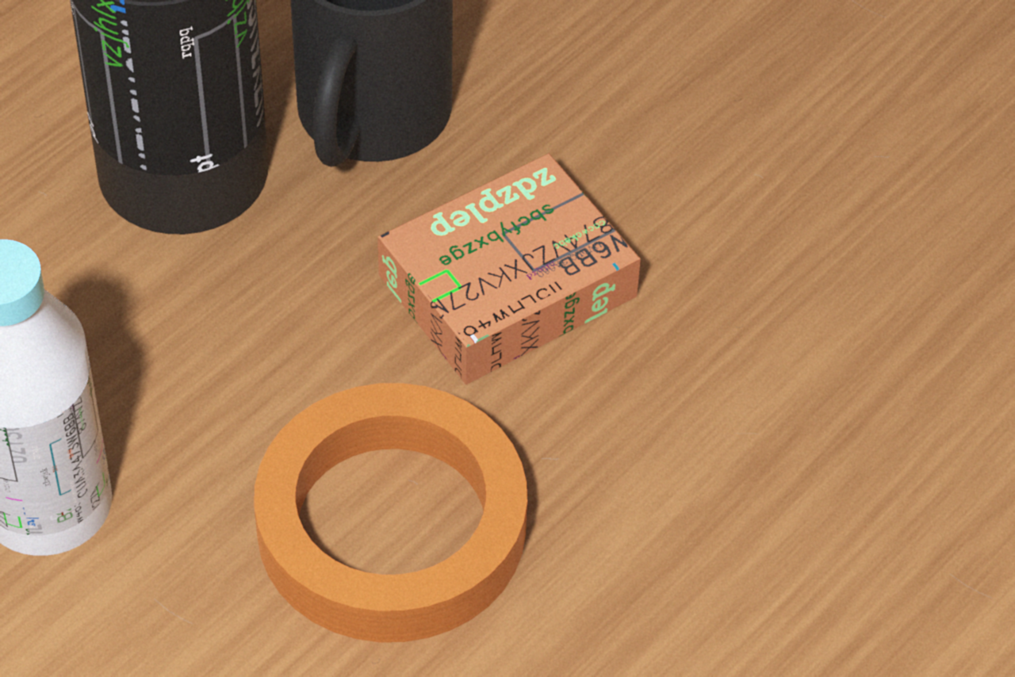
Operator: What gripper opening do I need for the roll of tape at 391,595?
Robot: 107 mm
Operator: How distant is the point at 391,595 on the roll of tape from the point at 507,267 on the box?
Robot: 166 mm or so.
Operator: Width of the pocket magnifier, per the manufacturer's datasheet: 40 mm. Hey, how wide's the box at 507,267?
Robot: Probably around 92 mm.
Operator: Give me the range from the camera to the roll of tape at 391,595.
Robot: 1051 mm or so.
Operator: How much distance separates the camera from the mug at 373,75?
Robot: It's roughly 1169 mm from the lens.
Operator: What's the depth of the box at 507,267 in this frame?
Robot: Somewhere near 1145 mm.
